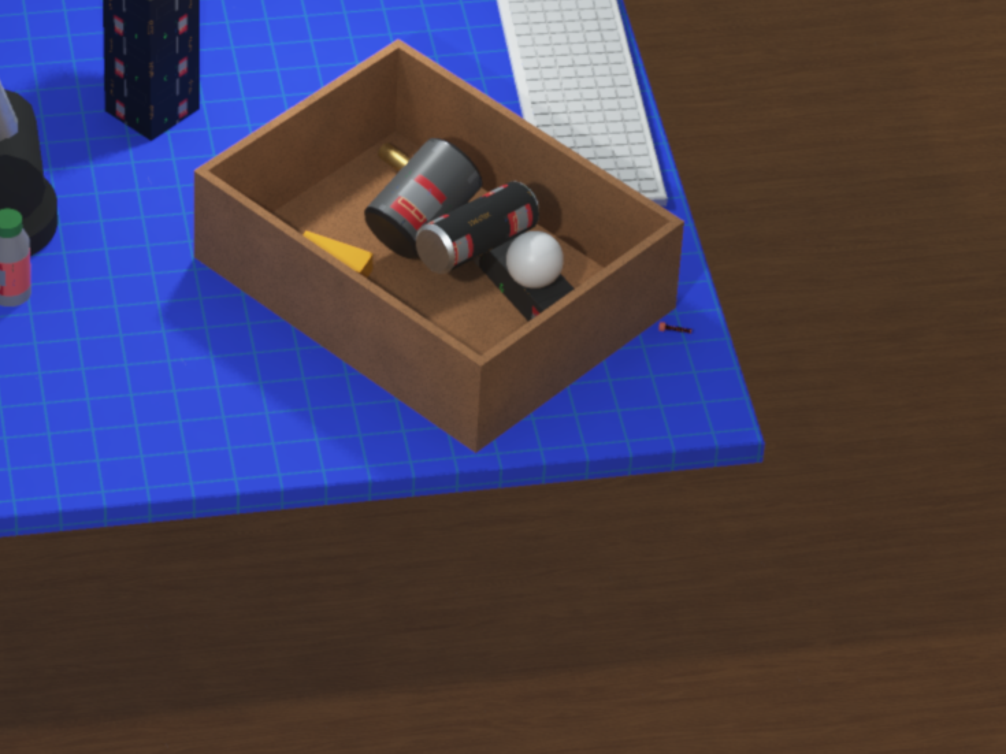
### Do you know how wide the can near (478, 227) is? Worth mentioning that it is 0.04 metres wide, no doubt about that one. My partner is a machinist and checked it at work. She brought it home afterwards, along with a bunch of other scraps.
0.04 metres

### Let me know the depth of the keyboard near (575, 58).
3.64 metres

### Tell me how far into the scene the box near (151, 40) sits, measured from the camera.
3.5 metres

